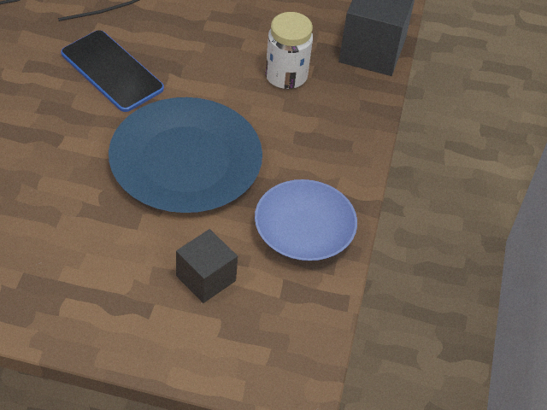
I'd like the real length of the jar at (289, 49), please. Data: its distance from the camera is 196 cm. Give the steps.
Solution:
Depth = 196.0 cm (from the question)
Edge pixels: (285, 88), (293, 12)
Apparent span = sqrt((293 - 285)^2 + (88 - 12)^2) = 76 px
Focal length ≈ 1060 px
Real span = depth * apparent span / focal length = 196.0 * 76 / 1060 = 14.1 cm
